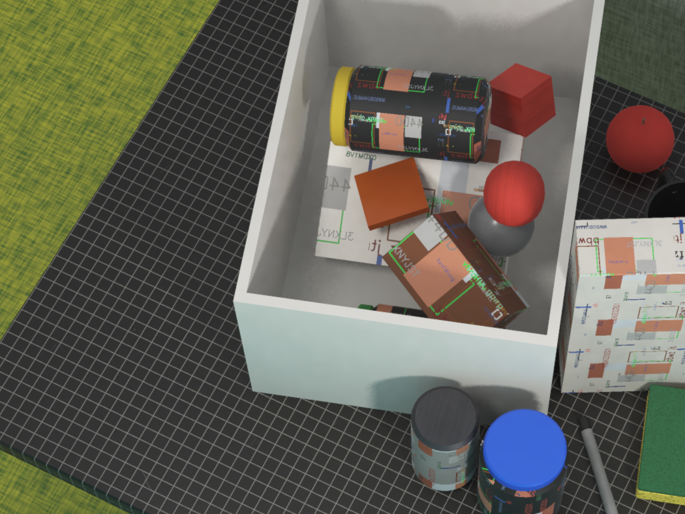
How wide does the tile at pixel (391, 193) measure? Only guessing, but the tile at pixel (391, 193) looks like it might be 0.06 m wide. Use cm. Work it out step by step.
Distance from the camera ≈ 200.8 cm
Edge pixels: (361, 203), (421, 184)
Size in pixels = sqrt((421 - 361)^2 + (203 - 184)^2) = 63 px
Focal length ≈ 2000 px
Real size = distance from the camera * size in pixels / focal length = 200.8 * 63 / 2000 = 6.3 cm
